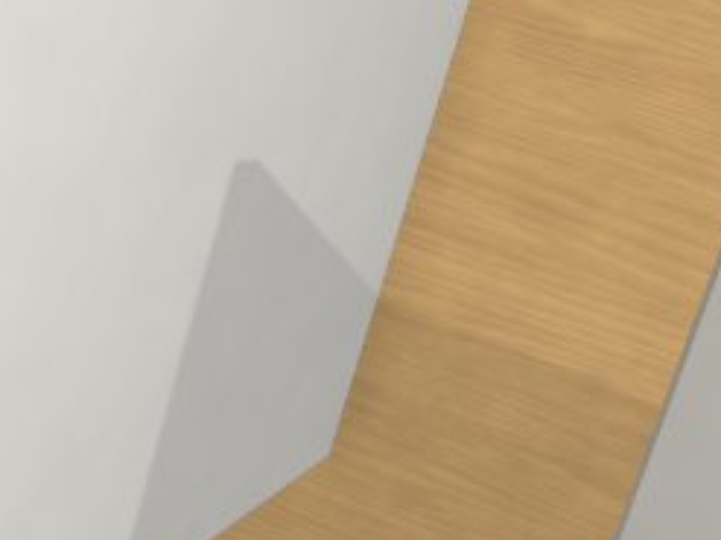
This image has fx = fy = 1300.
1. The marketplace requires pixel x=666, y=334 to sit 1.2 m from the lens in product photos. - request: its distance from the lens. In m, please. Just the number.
1.289
